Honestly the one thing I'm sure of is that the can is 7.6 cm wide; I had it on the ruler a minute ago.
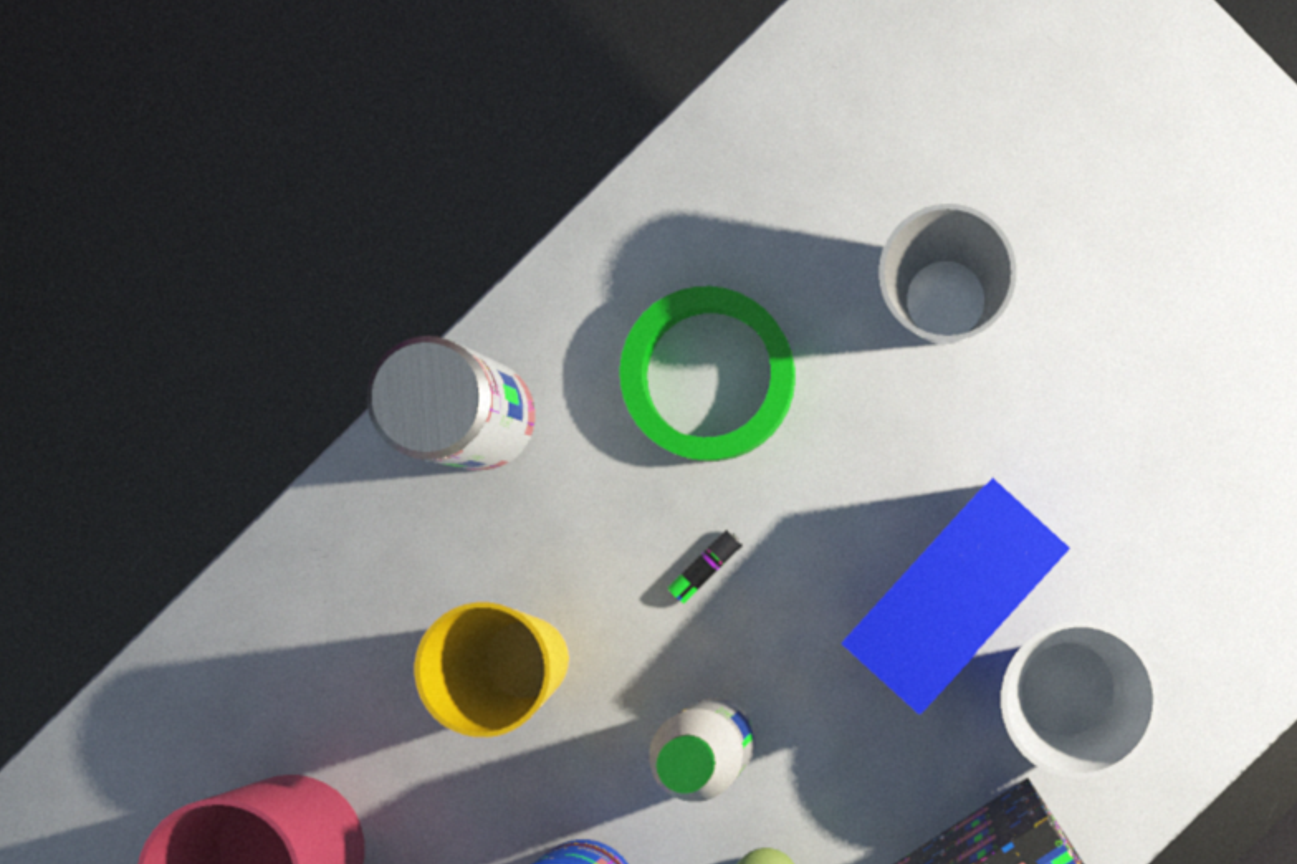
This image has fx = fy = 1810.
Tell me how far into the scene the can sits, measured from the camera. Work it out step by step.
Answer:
Actual size ≈ 7.6 cm (from the question)
Endpoints: (426, 459), (475, 352)
Size in pixels = √((475 − 426)² + (459 − 352)²) = 118 px
Depth = focal length × actual size / size in pixels = 1810 × 7.6 / 118 = 116.6 cm
